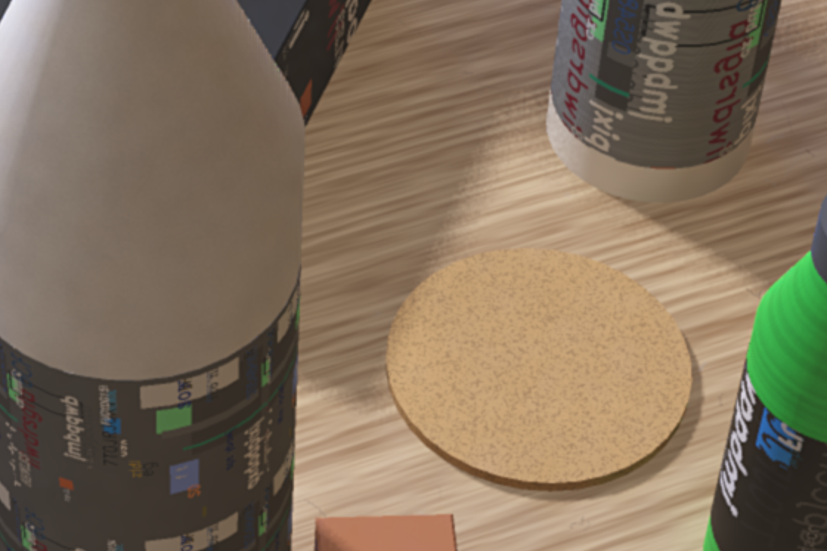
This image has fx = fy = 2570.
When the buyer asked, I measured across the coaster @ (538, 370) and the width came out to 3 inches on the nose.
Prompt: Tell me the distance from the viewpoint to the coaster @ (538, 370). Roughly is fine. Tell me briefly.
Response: Relative to the camera, the coaster @ (538, 370) sits at a depth of 25 inches.

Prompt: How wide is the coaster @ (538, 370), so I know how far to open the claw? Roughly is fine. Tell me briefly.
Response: Measured across, the coaster @ (538, 370) comes to 3 inches.

